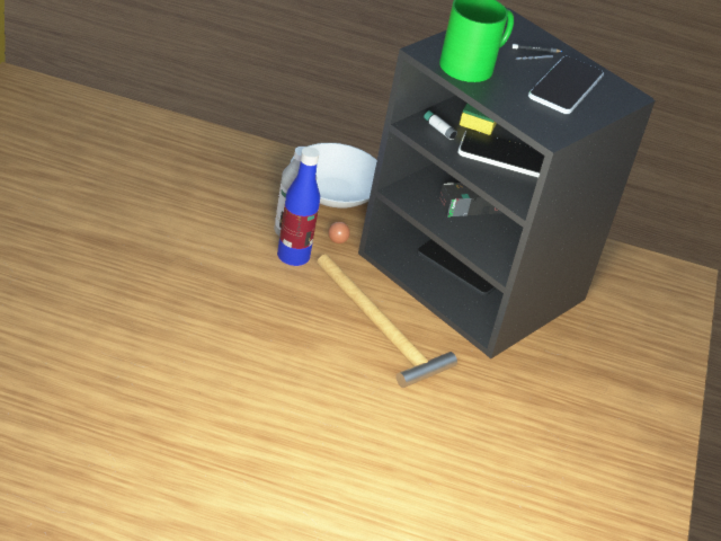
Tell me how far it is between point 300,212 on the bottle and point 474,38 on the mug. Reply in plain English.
The straight-line distance between point 300,212 on the bottle and point 474,38 on the mug is 0.46 m.
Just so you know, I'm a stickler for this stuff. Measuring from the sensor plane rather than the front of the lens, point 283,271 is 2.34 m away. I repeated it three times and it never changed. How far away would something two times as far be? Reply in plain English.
That comes to 4.68 m.
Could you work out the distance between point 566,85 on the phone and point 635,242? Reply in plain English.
In the real scene, point 566,85 on the phone and point 635,242 are separated by 1.6 m, point to point.
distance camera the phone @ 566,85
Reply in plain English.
Along the camera's viewing axis, the phone @ 566,85 is 2.12 m out.
